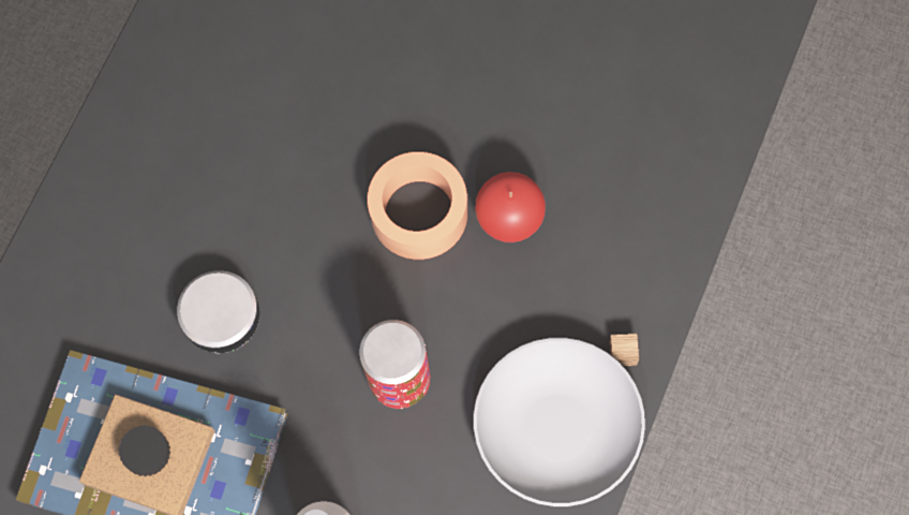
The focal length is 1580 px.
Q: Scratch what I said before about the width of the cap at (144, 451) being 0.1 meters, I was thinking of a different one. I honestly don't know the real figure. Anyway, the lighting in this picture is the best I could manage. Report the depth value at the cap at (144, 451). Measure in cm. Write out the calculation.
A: Physical size ≈ 5.2 cm
Edge pixels: (126, 433), (161, 468)
Apparent size = √((161 − 126)² + (468 − 433)²) = 49 px
Depth = focal length × physical size ÷ apparent size = 1580 × 5.2 ÷ 49 = 167.7 cm
